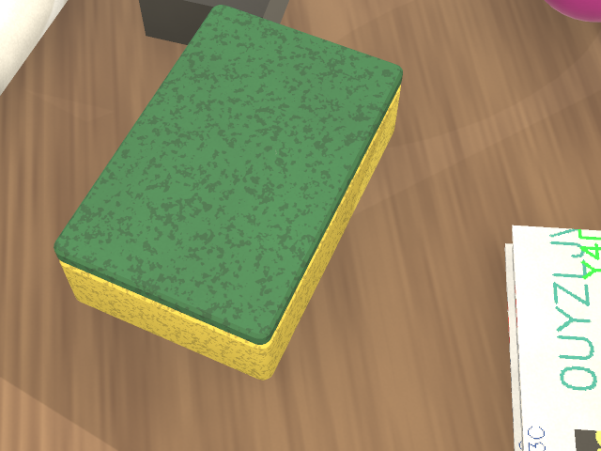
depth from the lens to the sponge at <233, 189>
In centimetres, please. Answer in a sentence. The camera is separated from the sponge at <233, 189> by 27.4 cm.
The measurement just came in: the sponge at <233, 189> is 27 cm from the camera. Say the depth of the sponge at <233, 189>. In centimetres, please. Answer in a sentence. The range from the camera to the sponge at <233, 189> is 27 cm.
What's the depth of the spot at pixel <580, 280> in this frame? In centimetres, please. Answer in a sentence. The z-distance from the camera to the spot at pixel <580, 280> is 27.8 cm.
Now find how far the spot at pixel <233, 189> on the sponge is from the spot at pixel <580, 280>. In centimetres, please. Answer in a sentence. From the spot at pixel <233, 189> on the sponge to the spot at pixel <580, 280> it is 10.6 cm.
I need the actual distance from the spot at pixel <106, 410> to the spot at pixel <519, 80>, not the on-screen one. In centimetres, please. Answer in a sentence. In the real scene, the spot at pixel <106, 410> and the spot at pixel <519, 80> are separated by 18 cm, point to point.
